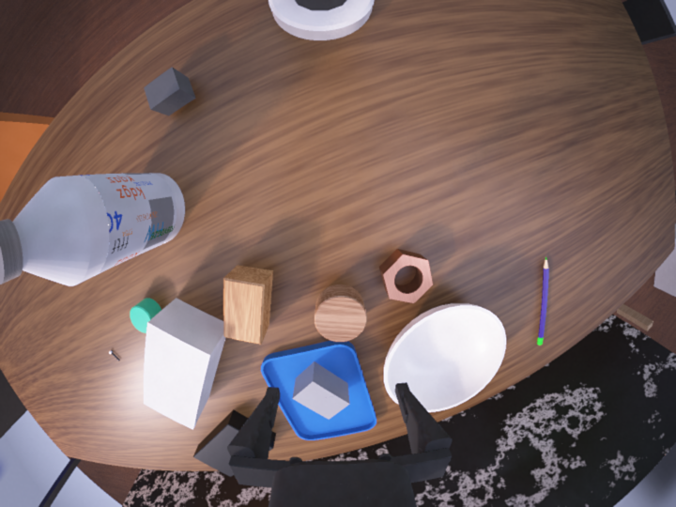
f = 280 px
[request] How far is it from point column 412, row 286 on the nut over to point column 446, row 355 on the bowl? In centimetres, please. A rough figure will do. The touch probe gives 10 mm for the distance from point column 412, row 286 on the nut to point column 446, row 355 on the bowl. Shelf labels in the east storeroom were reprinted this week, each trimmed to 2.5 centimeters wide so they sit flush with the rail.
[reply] Roughly 10 centimeters. The 10 mm figure must have the wrong number or unit.
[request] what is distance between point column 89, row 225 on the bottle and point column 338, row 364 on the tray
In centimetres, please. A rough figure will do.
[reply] about 24 centimeters
